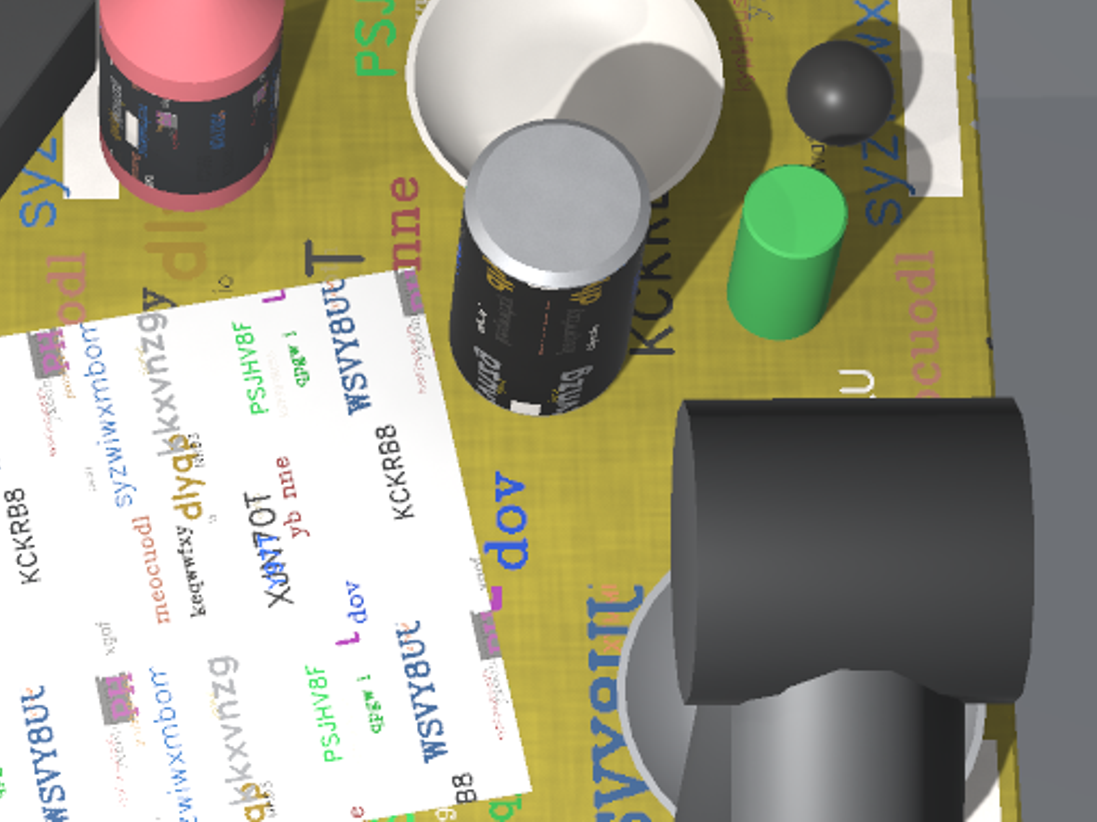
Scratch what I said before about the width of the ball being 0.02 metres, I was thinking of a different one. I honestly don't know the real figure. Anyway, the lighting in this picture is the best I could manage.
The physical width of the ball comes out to 0.04 metres.
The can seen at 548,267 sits 2.43 metres from the camera.
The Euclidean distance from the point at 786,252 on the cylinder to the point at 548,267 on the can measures 0.1 metres.
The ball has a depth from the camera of 2.56 metres.
